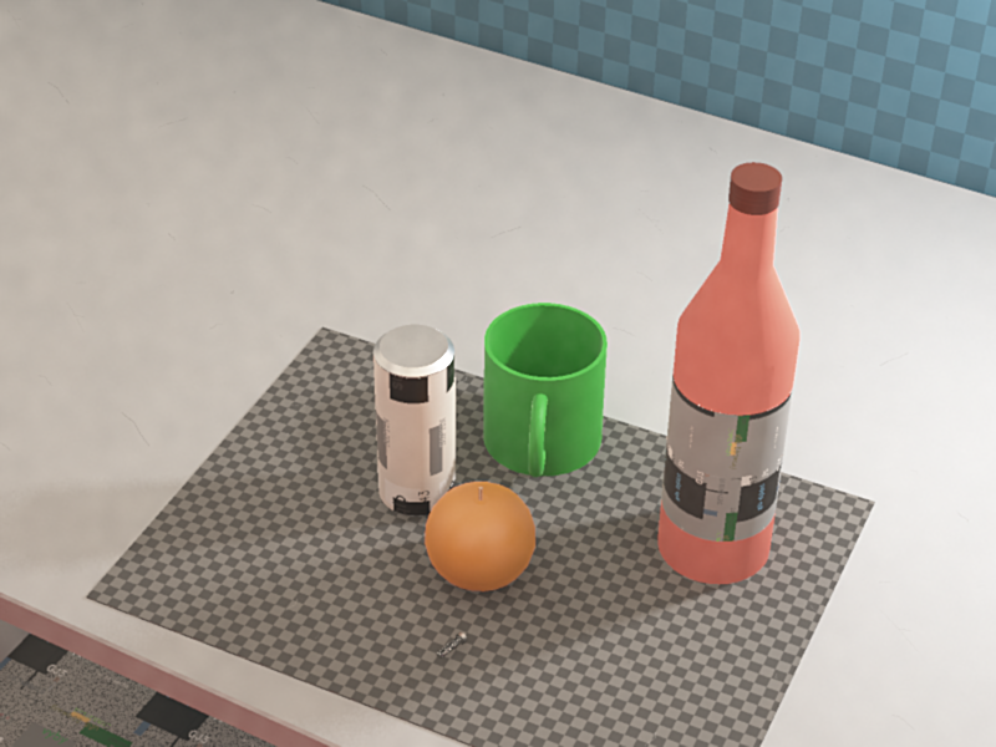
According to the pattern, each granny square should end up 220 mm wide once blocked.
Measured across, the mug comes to 83 mm.
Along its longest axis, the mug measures 127 mm.
